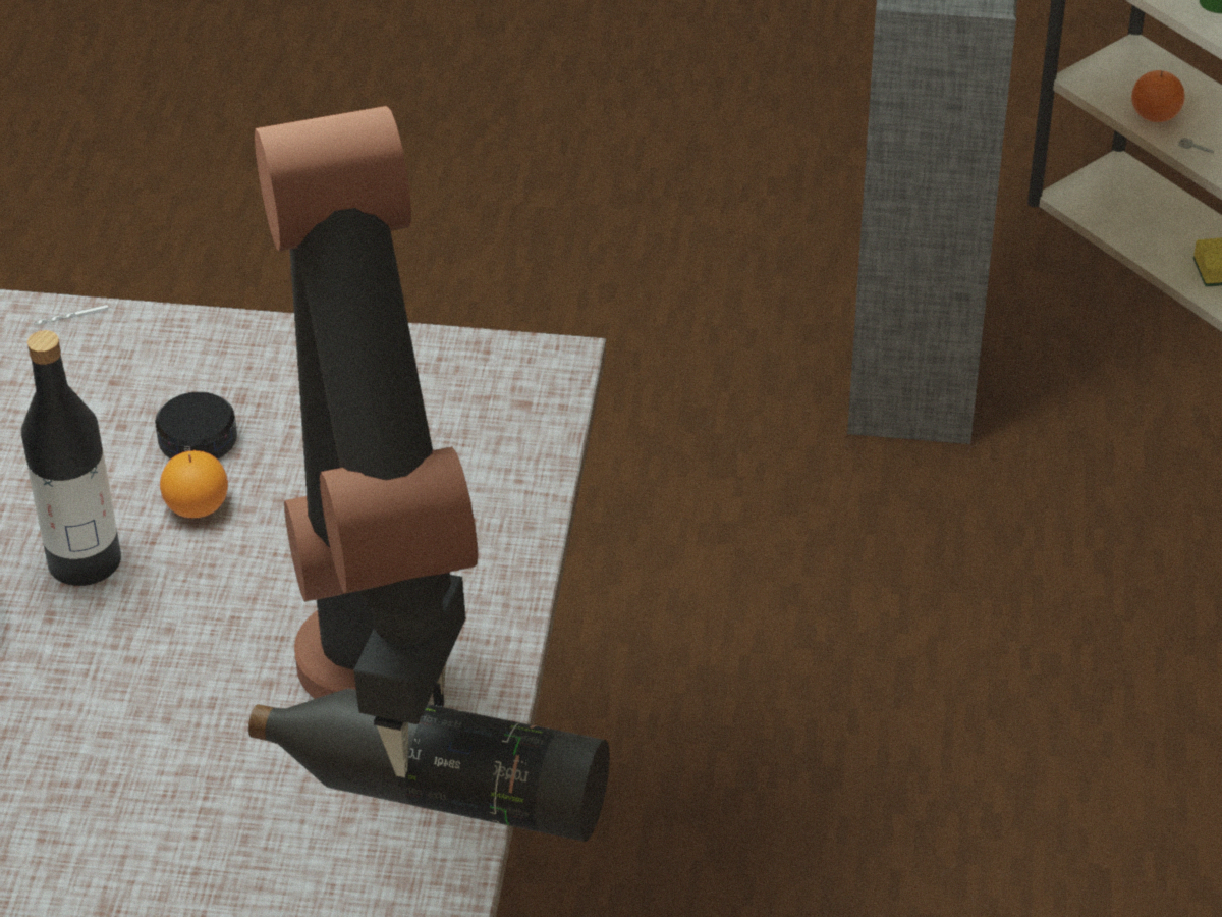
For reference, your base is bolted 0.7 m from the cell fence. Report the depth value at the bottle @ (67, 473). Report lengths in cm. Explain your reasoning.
Actual span ≈ 7.4 cm
Opposite edges: (27, 465), (101, 450)
Span in pixels = √((101 − 27)² + (465 − 450)²) = 76 px
Focal length ≈ 2920 px
Depth = focal length × actual span / span in pixels = 2920 × 7.4 / 76 = 284.3 cm
